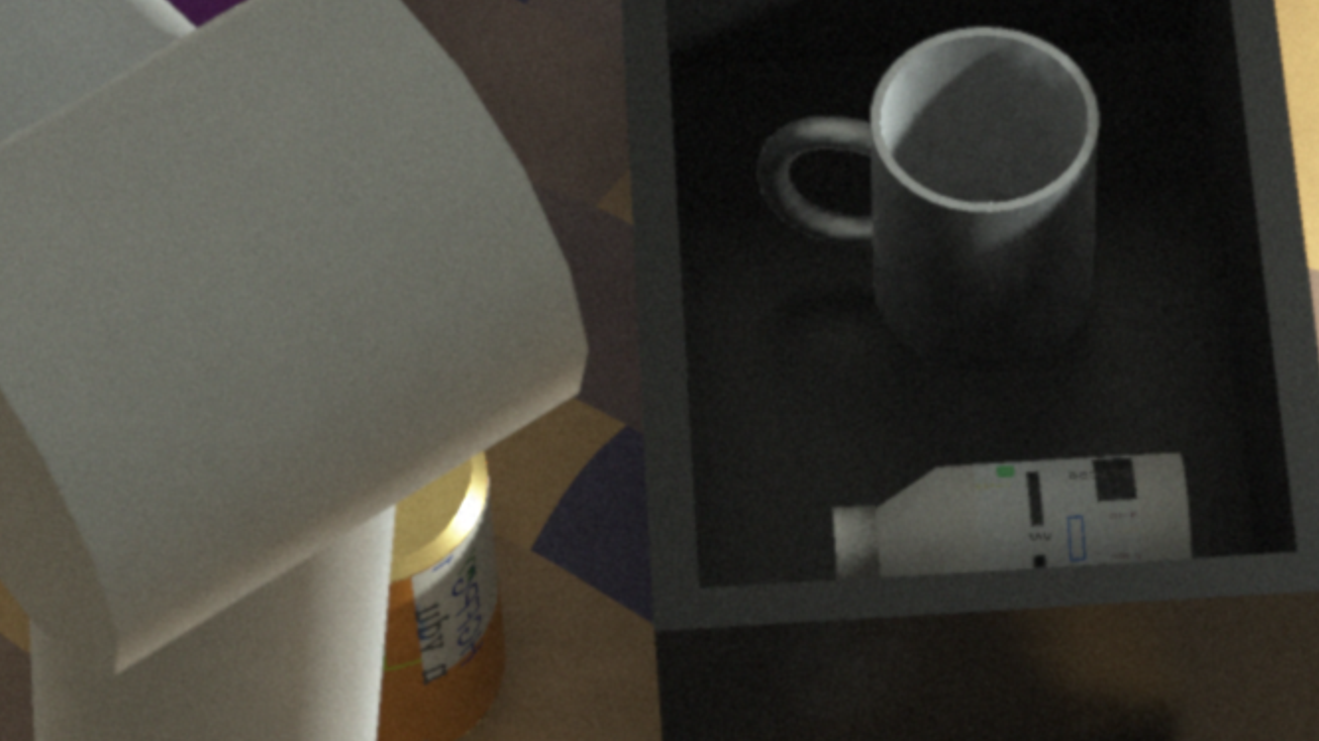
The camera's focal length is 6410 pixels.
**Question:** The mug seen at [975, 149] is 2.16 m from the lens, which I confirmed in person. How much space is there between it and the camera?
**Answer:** 2.16 m

